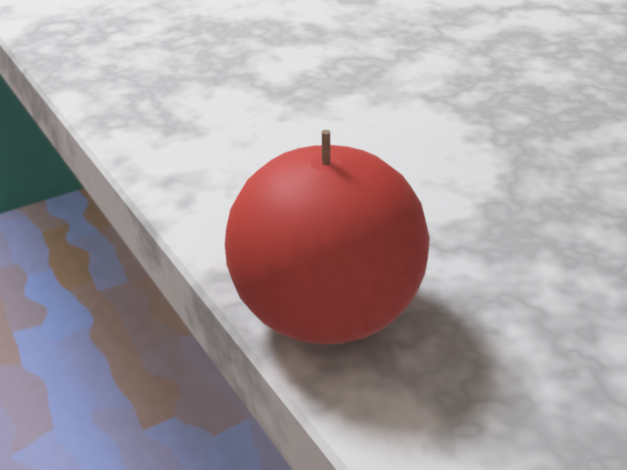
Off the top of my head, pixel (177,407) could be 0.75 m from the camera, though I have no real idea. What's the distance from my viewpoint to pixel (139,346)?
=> 1.345 m
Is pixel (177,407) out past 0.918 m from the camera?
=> Yes
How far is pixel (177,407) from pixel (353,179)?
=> 1.06 m
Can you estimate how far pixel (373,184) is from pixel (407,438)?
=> 0.071 m
